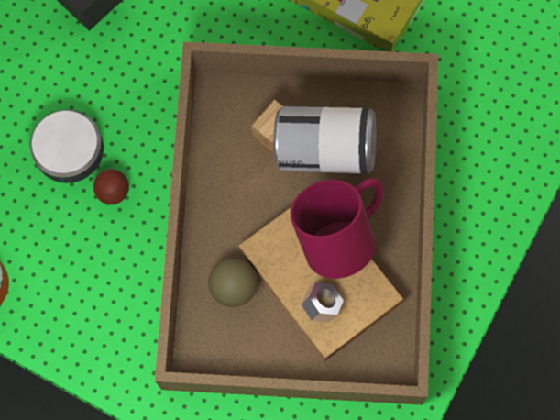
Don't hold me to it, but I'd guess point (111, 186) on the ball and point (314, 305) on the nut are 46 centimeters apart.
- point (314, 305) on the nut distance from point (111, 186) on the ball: 28 centimeters
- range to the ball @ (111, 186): 163 centimeters
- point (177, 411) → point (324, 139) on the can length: 35 centimeters
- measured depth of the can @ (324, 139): 156 centimeters
